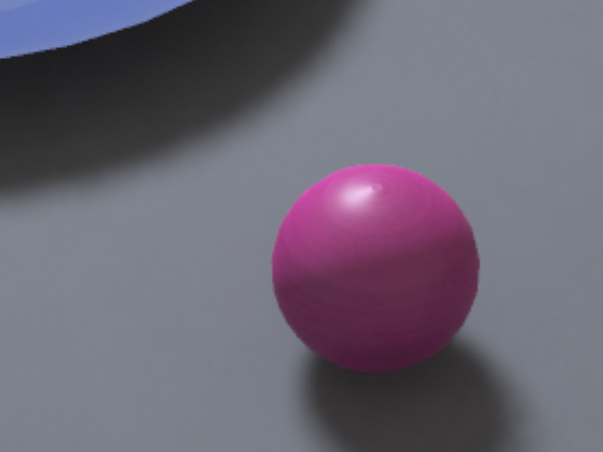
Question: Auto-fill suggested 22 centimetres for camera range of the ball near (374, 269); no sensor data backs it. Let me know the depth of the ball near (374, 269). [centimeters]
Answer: 50.3

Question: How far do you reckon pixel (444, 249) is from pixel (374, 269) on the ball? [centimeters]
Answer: 1.4

